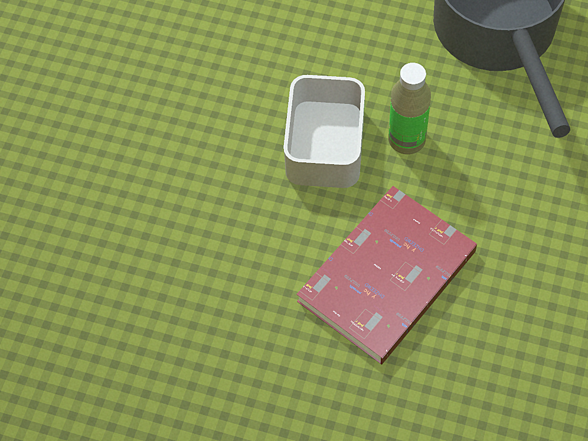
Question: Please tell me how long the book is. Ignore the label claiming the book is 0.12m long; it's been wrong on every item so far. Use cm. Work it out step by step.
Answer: Distance from the camera ≈ 150.7 cm
Endpoints: (337, 331), (434, 214)
Apparent span = √((434 - 337)² + (331 - 214)²) = 152 px
Focal length ≈ 1270 px
Actual span = distance from the camera × apparent span / focal length = 150.7 × 152 / 1270 = 18.0 cm
